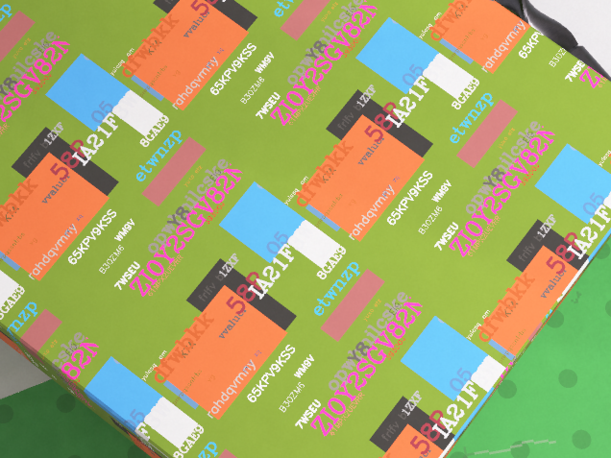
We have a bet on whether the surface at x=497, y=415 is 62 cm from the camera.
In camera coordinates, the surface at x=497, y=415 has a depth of 52 cm.
